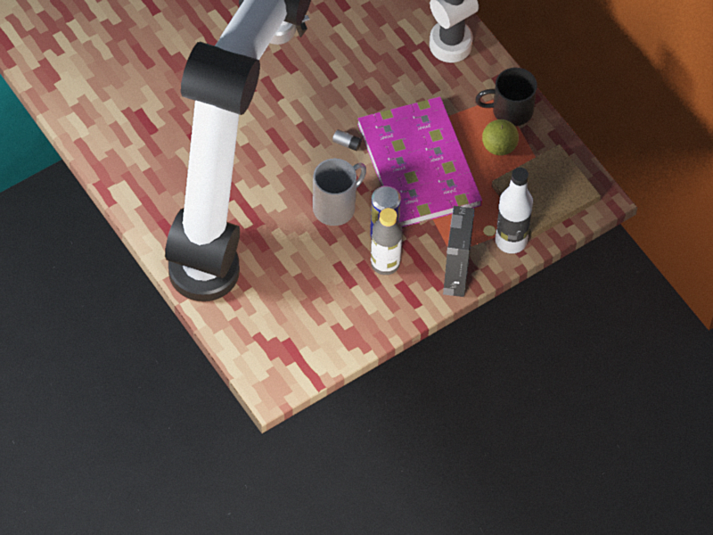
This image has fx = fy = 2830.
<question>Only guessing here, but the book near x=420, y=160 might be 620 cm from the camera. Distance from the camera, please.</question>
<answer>536 cm</answer>
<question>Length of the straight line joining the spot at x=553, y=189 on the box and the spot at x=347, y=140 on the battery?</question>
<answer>40 cm</answer>
